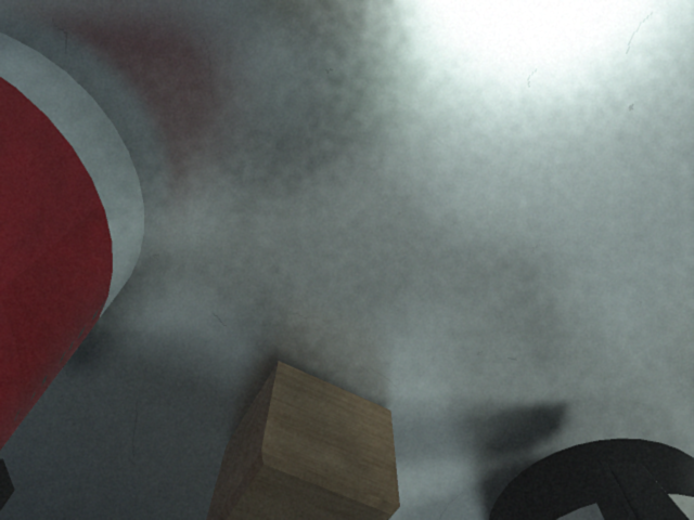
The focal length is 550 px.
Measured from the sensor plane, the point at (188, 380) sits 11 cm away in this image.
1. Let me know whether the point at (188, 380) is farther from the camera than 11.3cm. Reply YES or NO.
NO
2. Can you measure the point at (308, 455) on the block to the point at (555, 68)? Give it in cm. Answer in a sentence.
I get 7.2cm.
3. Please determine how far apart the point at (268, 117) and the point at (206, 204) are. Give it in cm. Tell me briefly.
Straight line: 1.8cm.
